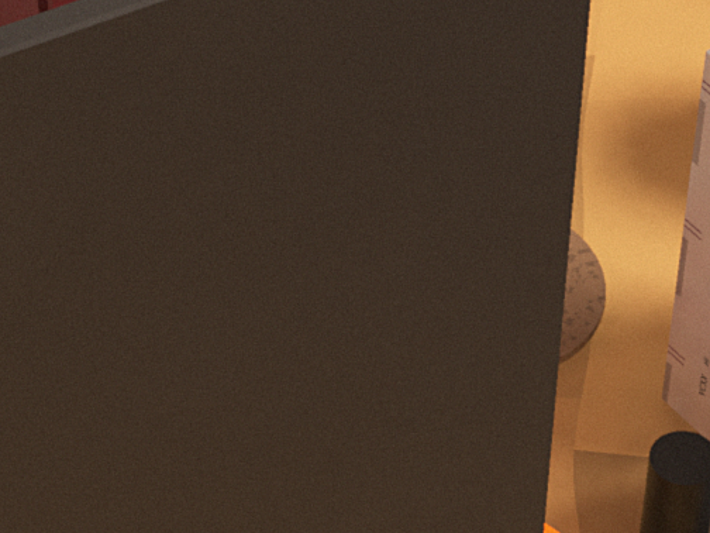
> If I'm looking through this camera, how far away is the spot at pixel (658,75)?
50.3 inches
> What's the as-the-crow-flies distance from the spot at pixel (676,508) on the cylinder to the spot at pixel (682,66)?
10.9 inches
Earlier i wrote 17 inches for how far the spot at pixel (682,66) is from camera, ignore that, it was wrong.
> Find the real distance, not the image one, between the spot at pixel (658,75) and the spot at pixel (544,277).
21.3 inches
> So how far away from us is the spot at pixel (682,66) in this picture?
50.4 inches
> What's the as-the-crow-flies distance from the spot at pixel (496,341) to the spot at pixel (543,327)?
0.5 inches
